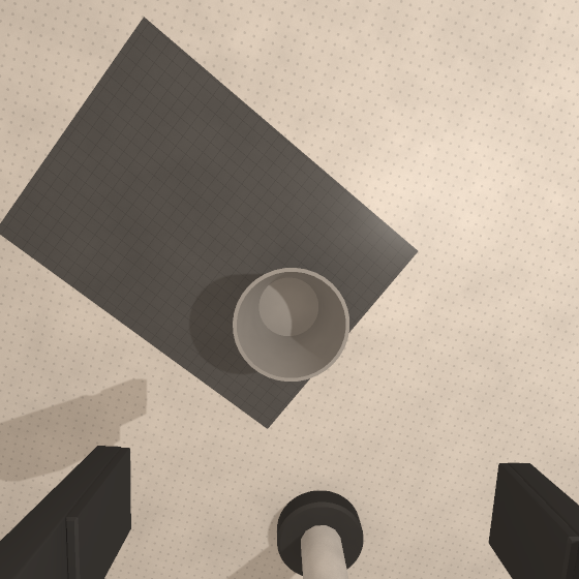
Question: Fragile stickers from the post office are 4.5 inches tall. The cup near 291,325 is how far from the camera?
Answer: about 14.4 inches

